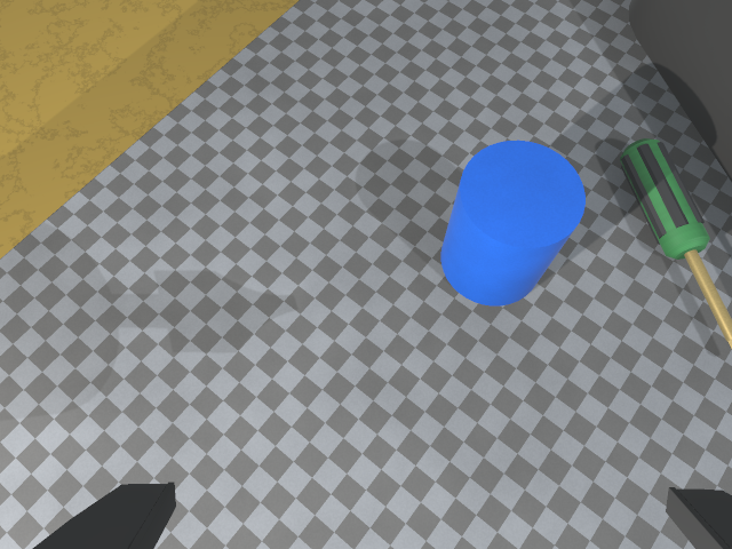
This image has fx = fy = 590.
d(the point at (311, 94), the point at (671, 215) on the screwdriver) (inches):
7.3
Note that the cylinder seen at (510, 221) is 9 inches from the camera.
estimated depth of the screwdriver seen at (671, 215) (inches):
11
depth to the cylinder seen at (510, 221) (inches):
9
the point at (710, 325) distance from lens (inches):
11
